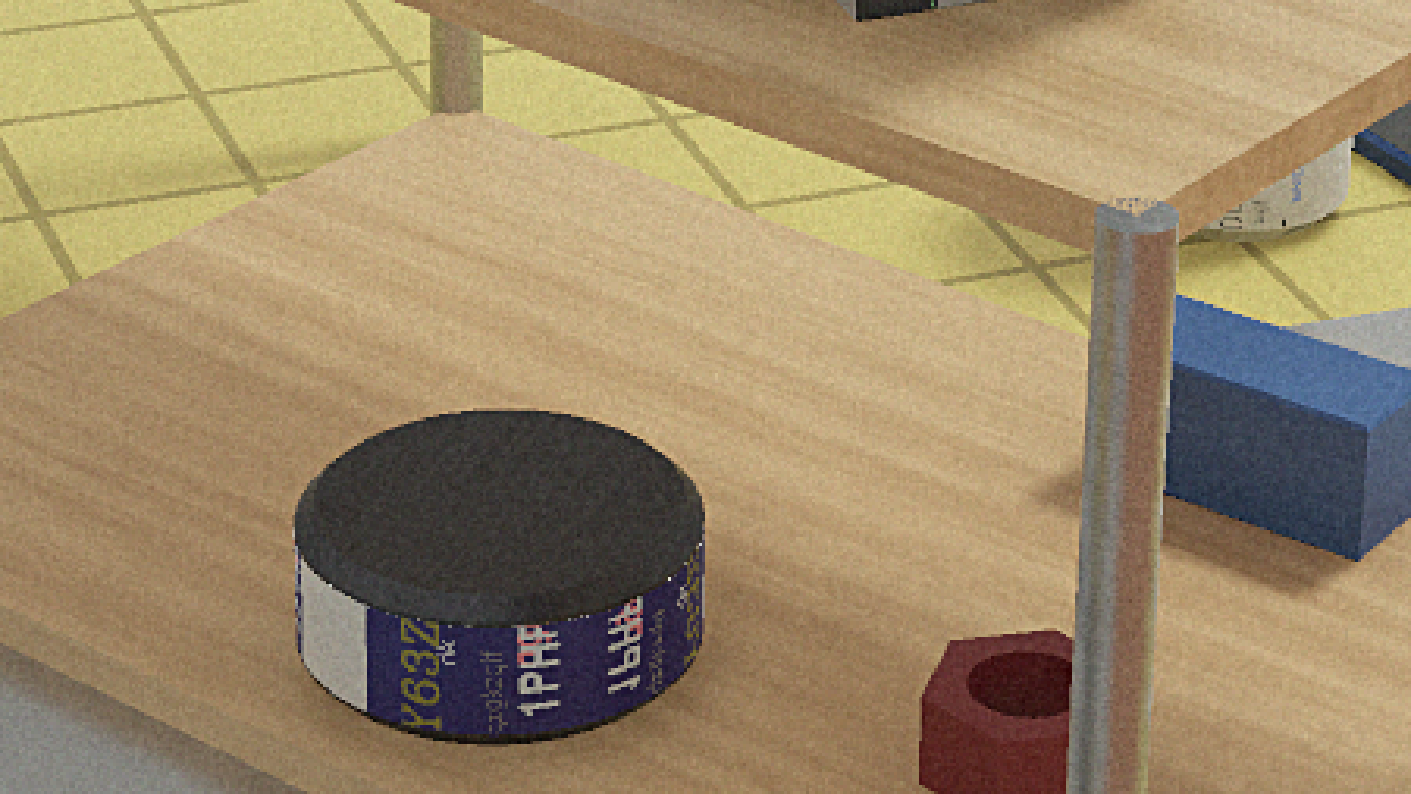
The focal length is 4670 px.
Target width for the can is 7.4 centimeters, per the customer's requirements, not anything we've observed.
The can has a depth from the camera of 93.9 centimeters.
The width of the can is 8.3 centimeters.
